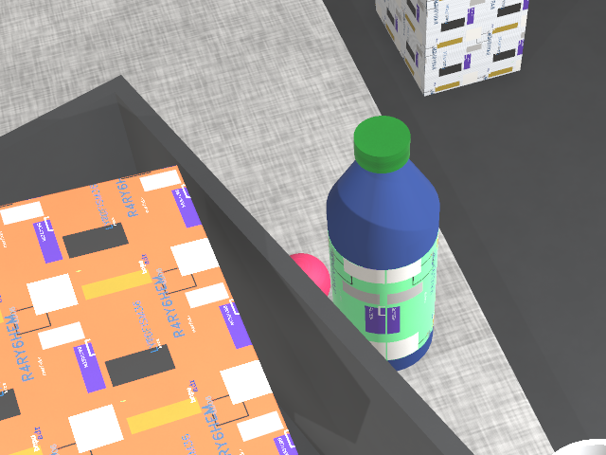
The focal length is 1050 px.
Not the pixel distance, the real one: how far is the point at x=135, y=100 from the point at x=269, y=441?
9.3 inches
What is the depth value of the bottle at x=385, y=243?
22.7 inches
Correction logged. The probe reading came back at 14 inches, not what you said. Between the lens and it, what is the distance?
14 inches
